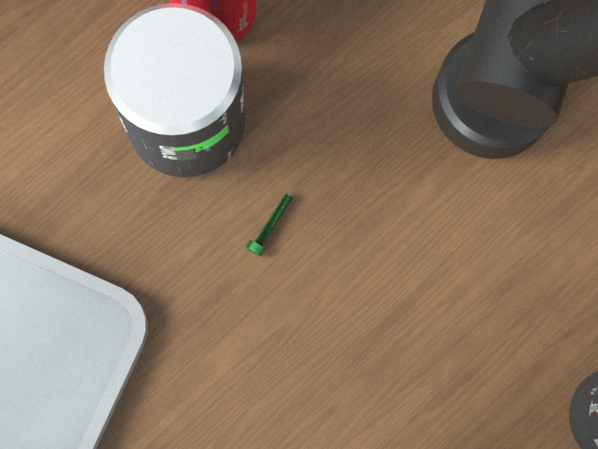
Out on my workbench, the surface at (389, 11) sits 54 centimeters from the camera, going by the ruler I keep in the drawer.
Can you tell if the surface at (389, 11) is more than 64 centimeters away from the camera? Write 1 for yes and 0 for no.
0
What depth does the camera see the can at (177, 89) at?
~44.6 centimeters.
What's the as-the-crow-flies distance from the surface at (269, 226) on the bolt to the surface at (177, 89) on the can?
~9.2 centimeters.
